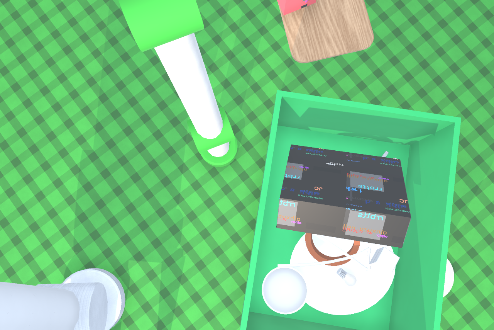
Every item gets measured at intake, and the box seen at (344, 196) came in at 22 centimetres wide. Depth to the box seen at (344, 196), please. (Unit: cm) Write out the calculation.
Physical span = 22.0 cm (your figure)
Edges: (282, 184), (408, 204)
Span in pixels = sqrt((408 - 282)^2 + (204 - 184)^2) = 128 px
Focal length: about 470 px
Distance = focal length * physical span / span in pixels = 470 * 22.0 / 128 = 80.8 cm
